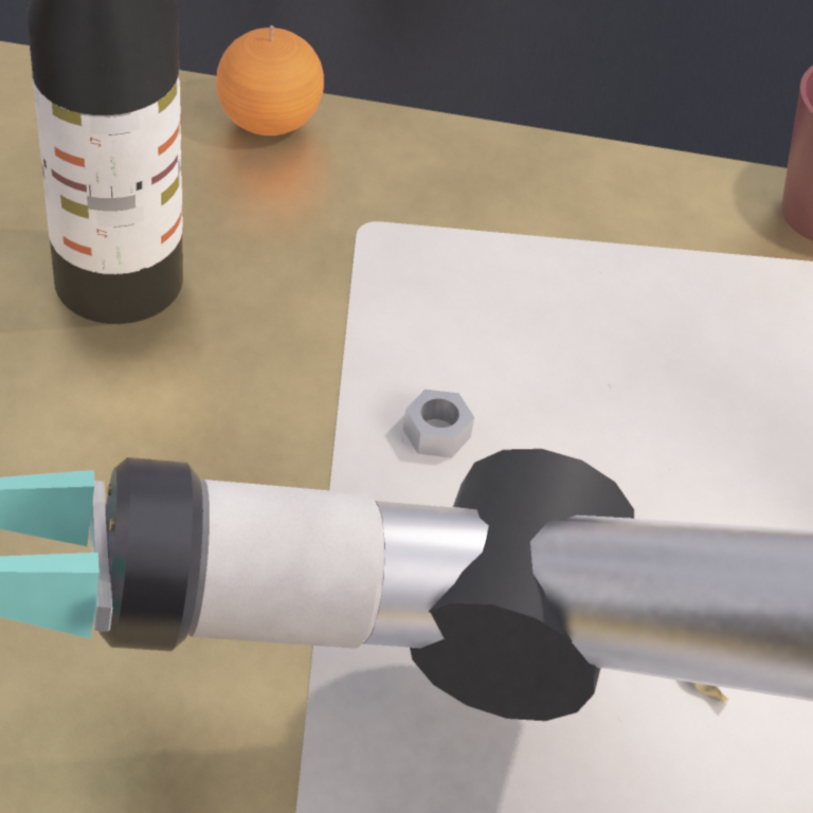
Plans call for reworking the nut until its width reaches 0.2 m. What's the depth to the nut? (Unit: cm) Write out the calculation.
True span ≈ 3.6 cm
Edge pixels: (405, 419), (472, 427)
Span in the image = √((472 − 405)² + (427 − 419)²) = 67 px
Focal length ≈ 1590 px
Distance = focal length × true span ÷ span in the image = 1590 × 3.6 ÷ 67 = 85.4 cm
